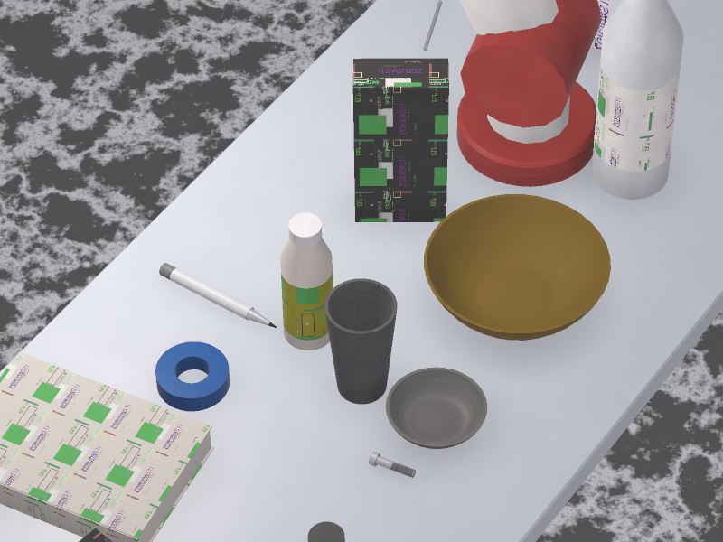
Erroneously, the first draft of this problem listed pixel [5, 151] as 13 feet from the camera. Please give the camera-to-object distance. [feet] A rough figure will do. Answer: approximately 12 feet
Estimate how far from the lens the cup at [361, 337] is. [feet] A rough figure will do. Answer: approximately 8 feet
